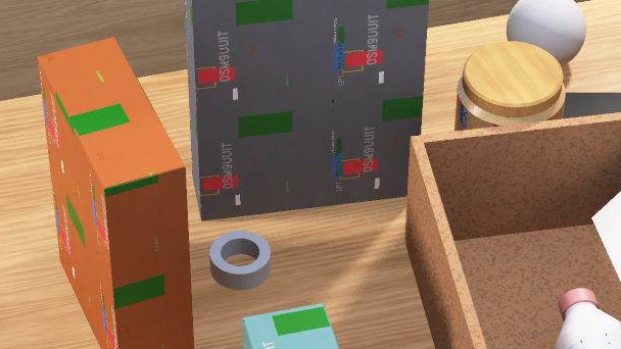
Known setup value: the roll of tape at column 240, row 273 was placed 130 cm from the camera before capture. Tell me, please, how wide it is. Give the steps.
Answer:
Distance from the camera = 130.0 cm (as stated)
Opposite edges: (210, 260), (270, 260)
Span in pixels = 270 - 210 = 60 px
Focal length ≈ 2150 px
Physical span = distance from the camera · span in pixels / focal length = 130.0 · 60 / 2150 = 3.6 cm
